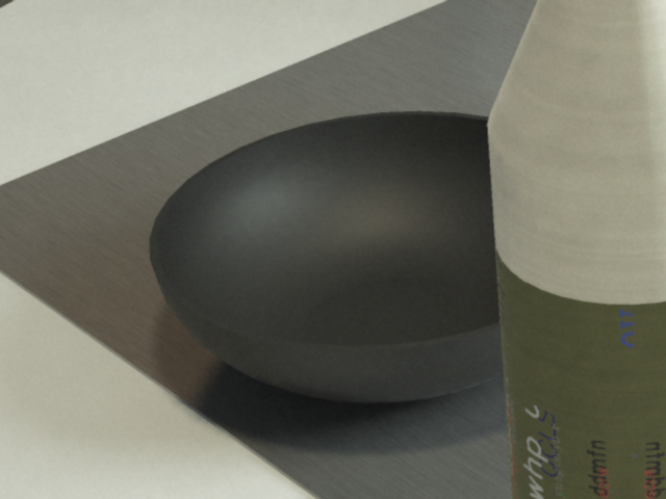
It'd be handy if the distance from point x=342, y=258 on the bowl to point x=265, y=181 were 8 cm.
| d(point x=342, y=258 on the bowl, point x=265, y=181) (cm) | 4 |
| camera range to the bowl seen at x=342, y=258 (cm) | 97 |
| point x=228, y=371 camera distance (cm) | 92 |
